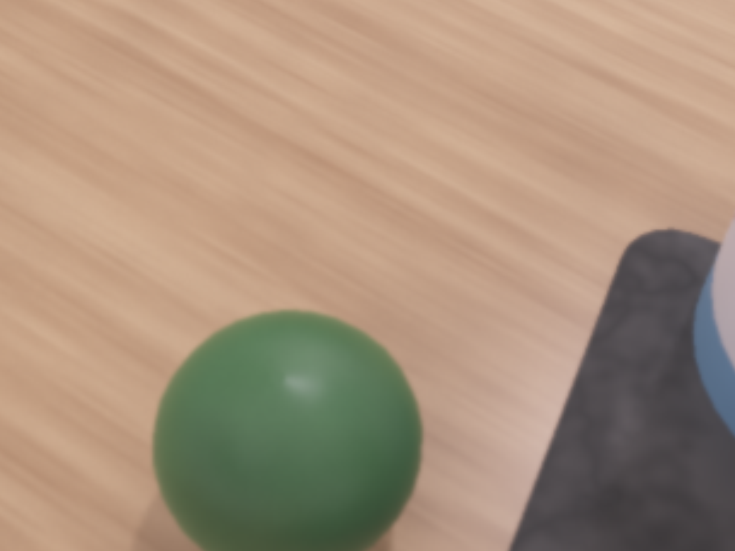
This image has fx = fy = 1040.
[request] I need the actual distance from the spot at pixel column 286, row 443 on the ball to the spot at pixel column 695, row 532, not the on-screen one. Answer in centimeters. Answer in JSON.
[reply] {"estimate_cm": 7.9}
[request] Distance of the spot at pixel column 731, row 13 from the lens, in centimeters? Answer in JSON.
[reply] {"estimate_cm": 25.6}
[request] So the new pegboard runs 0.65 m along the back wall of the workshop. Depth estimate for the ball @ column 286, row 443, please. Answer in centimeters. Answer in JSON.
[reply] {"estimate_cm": 14.8}
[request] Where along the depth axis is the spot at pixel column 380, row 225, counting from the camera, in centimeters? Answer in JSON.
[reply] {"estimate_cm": 22.1}
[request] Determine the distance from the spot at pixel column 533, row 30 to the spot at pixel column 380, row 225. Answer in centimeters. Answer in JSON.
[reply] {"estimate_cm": 7}
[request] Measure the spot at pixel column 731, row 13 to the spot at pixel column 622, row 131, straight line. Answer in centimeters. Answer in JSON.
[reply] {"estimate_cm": 5.2}
